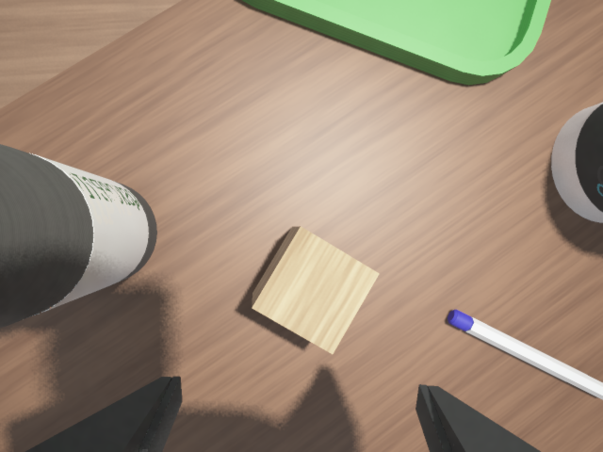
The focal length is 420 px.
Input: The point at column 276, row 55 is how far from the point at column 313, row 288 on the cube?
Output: 10.5 cm
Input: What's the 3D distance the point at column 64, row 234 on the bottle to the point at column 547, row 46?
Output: 21.8 cm
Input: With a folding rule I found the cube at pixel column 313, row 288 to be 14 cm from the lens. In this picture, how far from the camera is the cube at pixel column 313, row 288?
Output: 14 cm
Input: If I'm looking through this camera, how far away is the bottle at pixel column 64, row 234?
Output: 8.7 cm
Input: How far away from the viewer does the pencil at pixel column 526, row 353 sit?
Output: 17.5 cm
